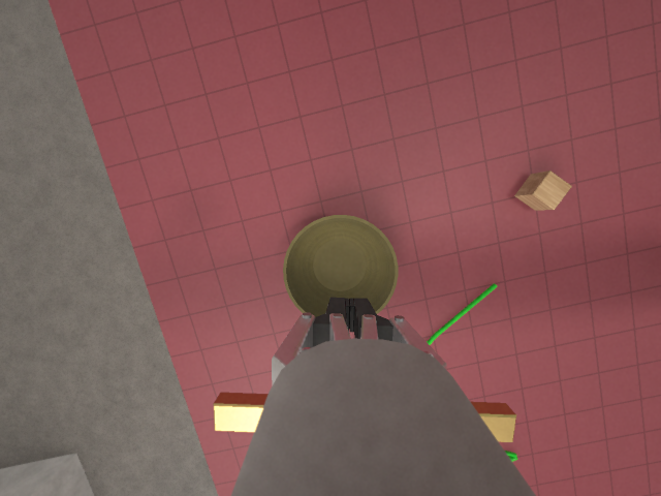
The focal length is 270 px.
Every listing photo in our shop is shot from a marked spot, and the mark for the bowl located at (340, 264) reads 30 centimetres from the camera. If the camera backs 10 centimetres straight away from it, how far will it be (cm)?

40 centimetres

